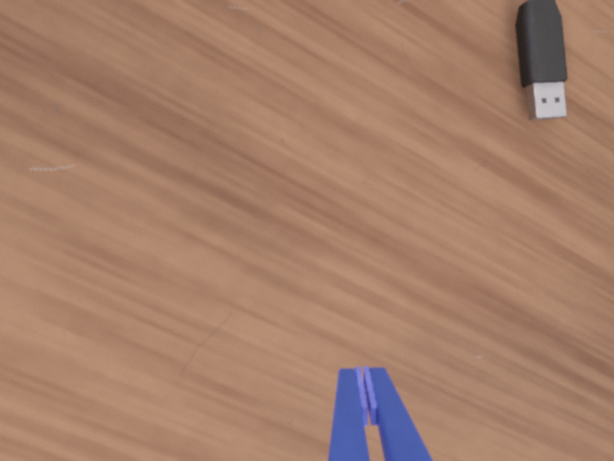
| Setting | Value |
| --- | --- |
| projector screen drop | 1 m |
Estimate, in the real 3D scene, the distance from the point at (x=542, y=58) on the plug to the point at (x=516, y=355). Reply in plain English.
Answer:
Taking depth into account, the point at (x=542, y=58) on the plug and the point at (x=516, y=355) are 0.1 m apart.
